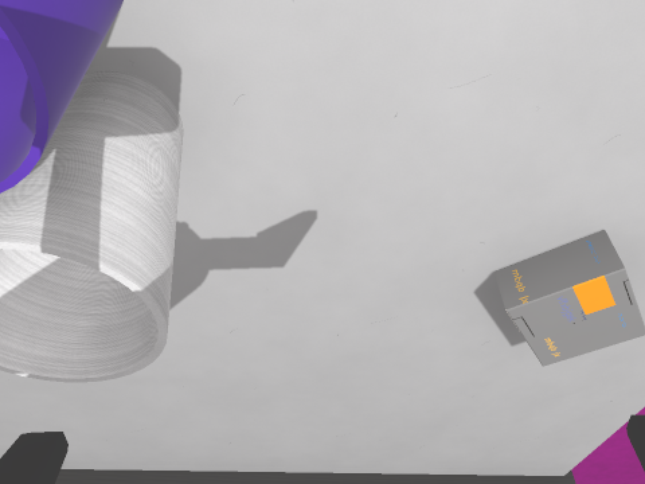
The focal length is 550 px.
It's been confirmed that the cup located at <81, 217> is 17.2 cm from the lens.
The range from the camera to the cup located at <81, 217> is 17.2 cm.
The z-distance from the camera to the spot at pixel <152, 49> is 23.7 cm.
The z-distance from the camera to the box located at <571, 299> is 32 cm.
